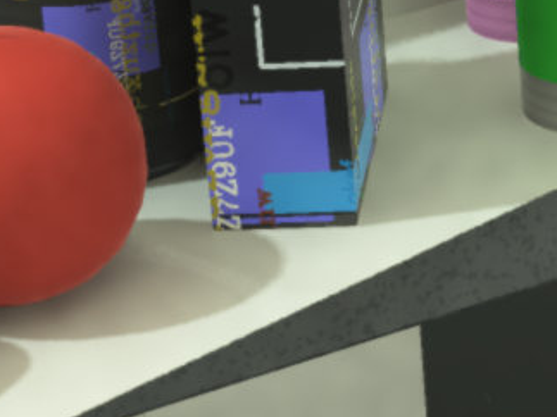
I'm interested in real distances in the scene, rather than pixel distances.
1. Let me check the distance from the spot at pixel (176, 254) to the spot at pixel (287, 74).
~5.6 cm
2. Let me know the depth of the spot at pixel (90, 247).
~87.9 cm
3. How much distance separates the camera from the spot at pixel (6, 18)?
~95.8 cm
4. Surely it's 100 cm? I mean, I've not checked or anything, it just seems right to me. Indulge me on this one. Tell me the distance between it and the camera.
~95.8 cm
